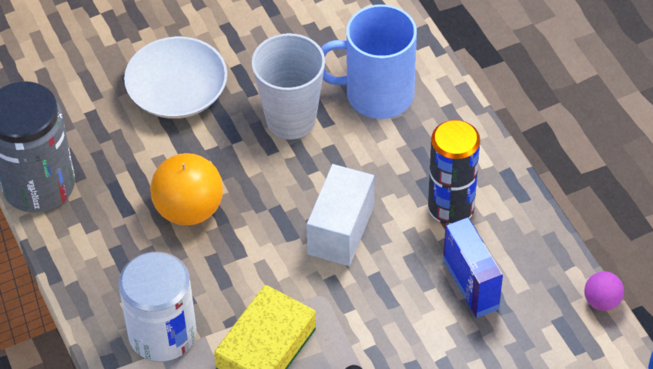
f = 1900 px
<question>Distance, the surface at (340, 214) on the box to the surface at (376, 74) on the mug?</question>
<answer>Straight-line distance, the surface at (340, 214) on the box to the surface at (376, 74) on the mug: 0.19 meters.</answer>
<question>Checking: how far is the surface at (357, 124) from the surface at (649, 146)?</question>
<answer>The direct distance between the surface at (357, 124) and the surface at (649, 146) works out to 1.25 meters.</answer>
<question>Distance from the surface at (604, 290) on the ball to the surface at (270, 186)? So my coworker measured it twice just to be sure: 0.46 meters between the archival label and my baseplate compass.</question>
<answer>The direct distance between the surface at (604, 290) on the ball and the surface at (270, 186) works out to 0.4 meters.</answer>
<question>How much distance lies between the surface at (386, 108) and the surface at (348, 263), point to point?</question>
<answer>The straight-line distance between the surface at (386, 108) and the surface at (348, 263) is 0.21 meters.</answer>
